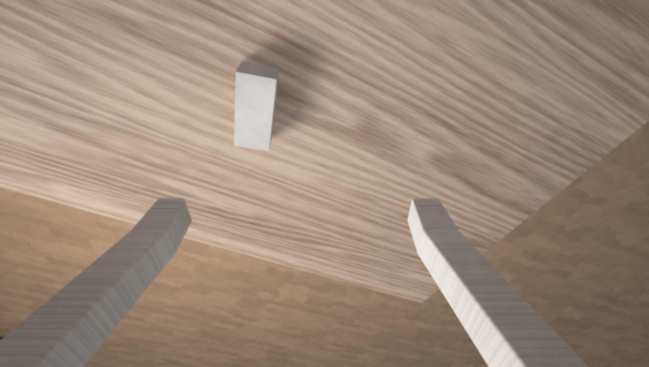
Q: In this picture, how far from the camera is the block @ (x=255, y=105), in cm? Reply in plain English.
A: The distance from the camera to the block @ (x=255, y=105) is 30.7 cm.
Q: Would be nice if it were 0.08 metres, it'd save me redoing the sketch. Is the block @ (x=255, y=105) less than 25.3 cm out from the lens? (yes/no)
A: no
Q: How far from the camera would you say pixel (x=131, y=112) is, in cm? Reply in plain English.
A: The depth of pixel (x=131, y=112) is 34 cm.
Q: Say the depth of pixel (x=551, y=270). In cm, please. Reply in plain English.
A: The distance from the camera to pixel (x=551, y=270) is 194.6 cm.
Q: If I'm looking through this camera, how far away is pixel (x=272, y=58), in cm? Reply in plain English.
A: Measured from the camera, pixel (x=272, y=58) is 30.7 cm away.
